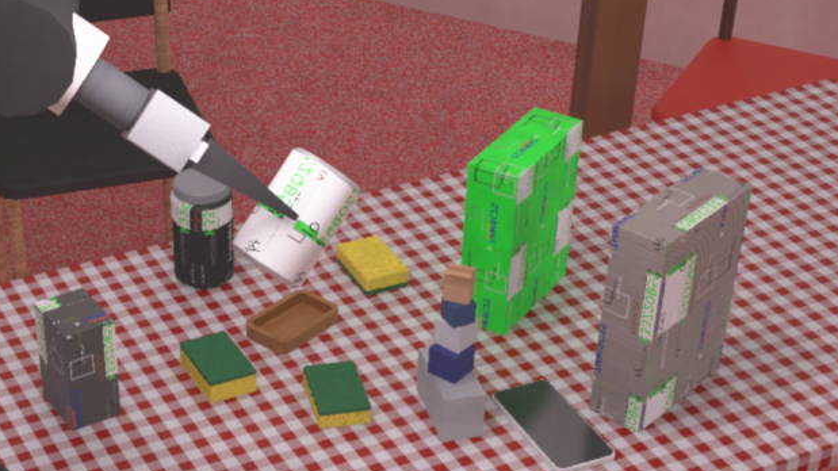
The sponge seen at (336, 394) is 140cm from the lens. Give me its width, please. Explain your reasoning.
Depth = 140.0 cm (from the question)
Opposite edges: (309, 397), (364, 390)
Apparent size = sqrt((364 - 309)**2 + (397 - 390)**2) = 55 px
Focal length ~ 1770 px
Real size = depth * apparent size / focal length = 140.0 * 55 / 1770 = 4.4 cm
